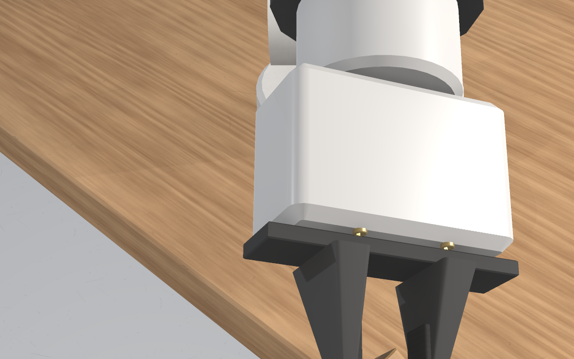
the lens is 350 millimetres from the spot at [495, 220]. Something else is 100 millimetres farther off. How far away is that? 450 millimetres
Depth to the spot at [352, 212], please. 331 millimetres
